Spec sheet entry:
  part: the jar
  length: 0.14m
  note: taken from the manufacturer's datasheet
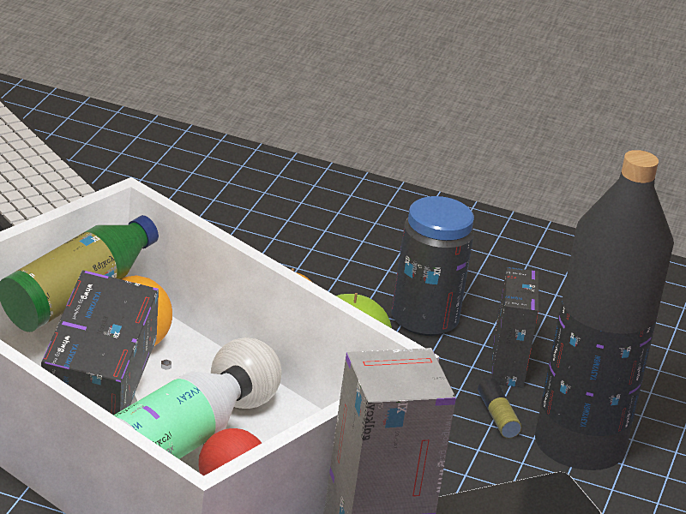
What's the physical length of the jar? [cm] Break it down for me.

Actual size ~ 14.0 cm (given)
Answer: 14.0 cm
